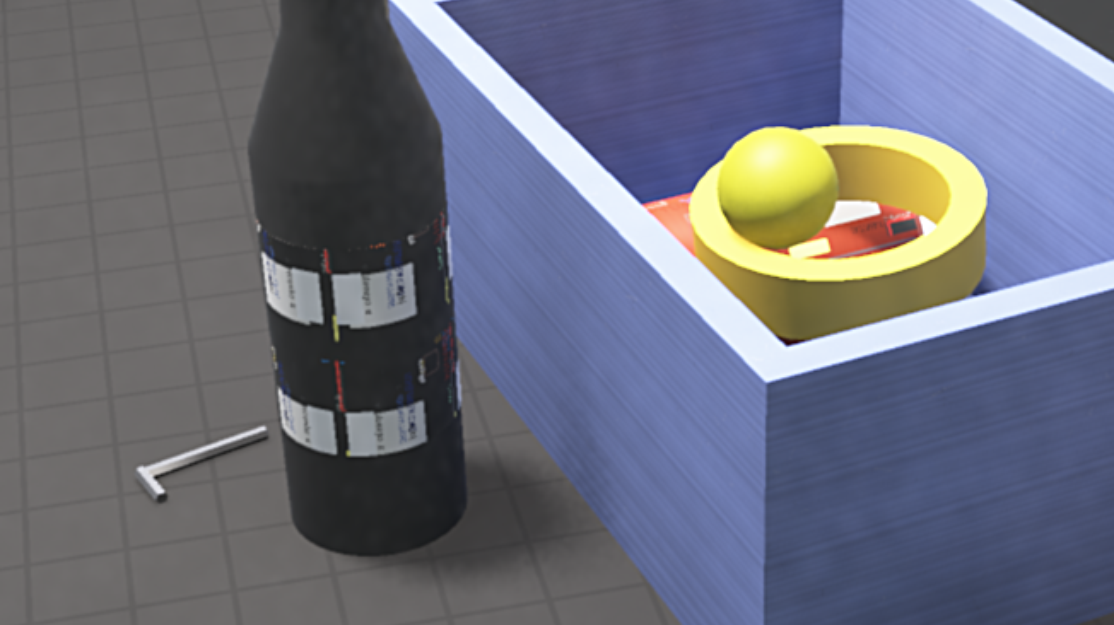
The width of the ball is 3.9 cm.
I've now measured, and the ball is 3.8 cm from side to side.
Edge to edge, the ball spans 3.8 cm.
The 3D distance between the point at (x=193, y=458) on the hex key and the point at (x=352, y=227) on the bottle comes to 14.5 cm.
